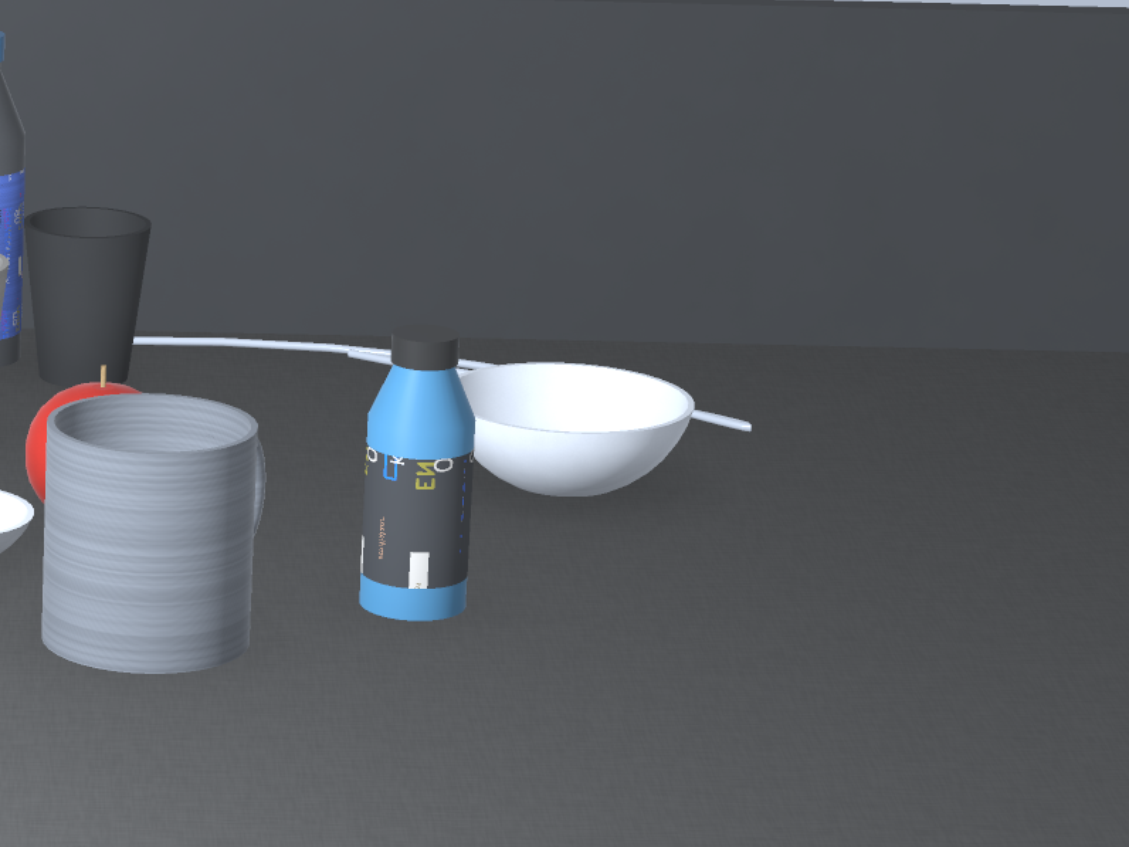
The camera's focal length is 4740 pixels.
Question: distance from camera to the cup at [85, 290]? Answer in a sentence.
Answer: That's 8 feet.

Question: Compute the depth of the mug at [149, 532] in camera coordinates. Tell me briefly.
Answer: Estimated at 6.6 feet.

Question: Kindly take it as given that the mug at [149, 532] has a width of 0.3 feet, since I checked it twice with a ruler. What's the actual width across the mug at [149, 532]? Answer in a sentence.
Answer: It's 0.3 feet.

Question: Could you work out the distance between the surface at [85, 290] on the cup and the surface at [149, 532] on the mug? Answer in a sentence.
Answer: It comes to 1.4 feet.

